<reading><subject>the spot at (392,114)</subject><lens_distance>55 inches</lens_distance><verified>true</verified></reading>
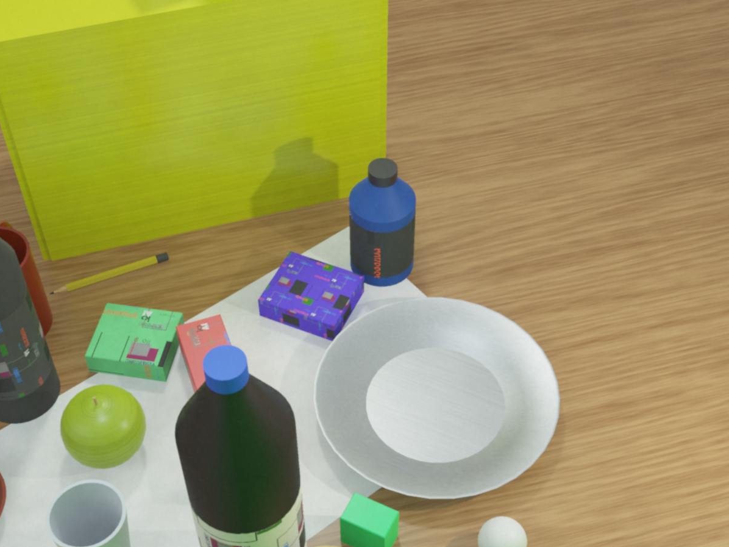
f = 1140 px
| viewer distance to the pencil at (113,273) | 48 inches |
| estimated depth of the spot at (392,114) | 55 inches |
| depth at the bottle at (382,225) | 45 inches |
